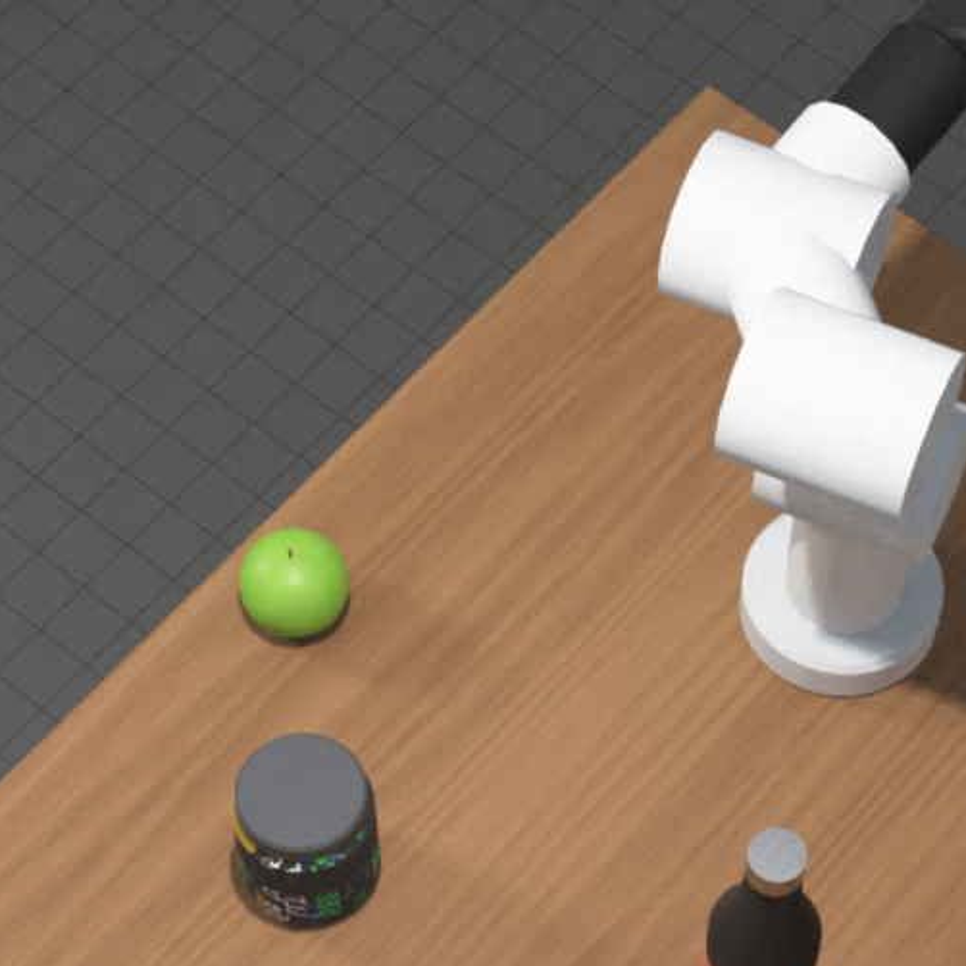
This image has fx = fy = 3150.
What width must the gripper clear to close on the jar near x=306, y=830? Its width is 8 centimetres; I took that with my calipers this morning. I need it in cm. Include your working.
Real size = 8.0 cm (your figure)
No estimate is needed, so the answer is 8.0 cm.
